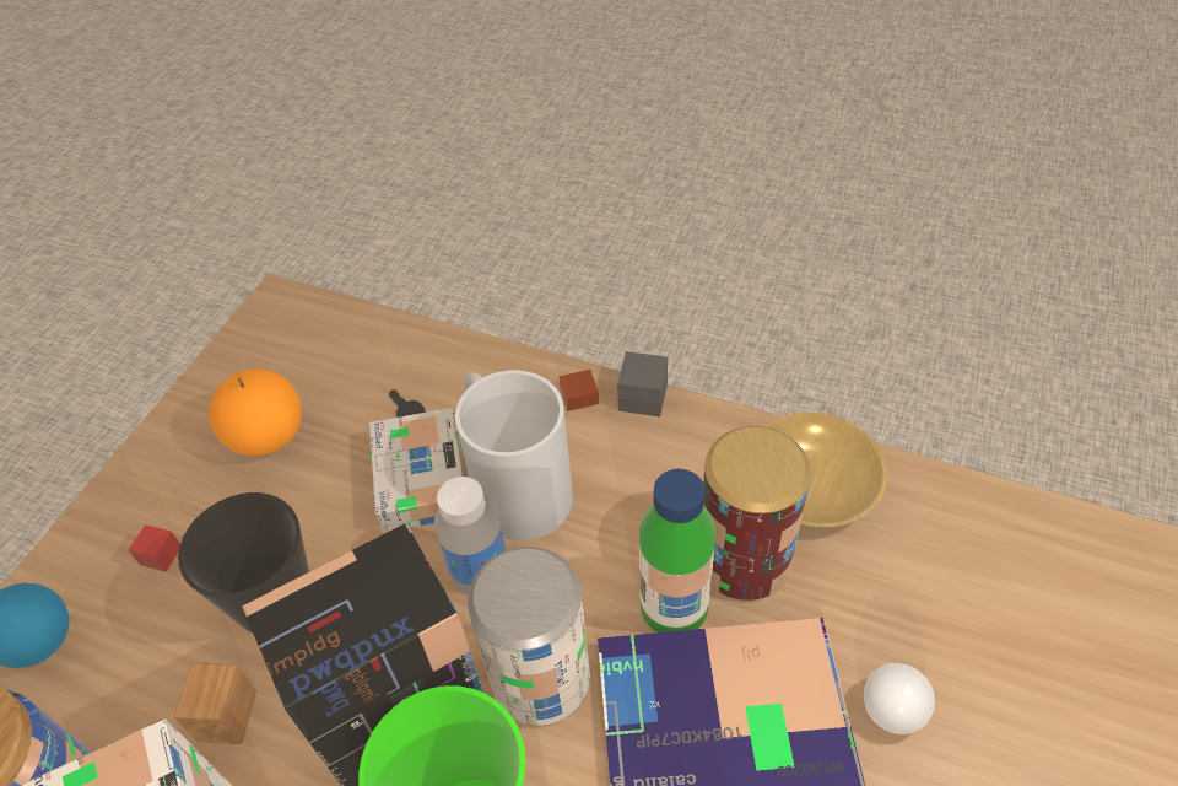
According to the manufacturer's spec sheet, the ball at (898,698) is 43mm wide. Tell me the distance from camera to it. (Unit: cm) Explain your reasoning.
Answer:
Physical span = 4.3 cm (from the question)
Endpoints: (864, 698), (934, 698)
Span in pixels = 934 − 864 = 70 px
Focal length ≈ 990 px
Depth = focal length × physical span ÷ span in pixels = 990 × 4.3 ÷ 70 = 60.8 cm
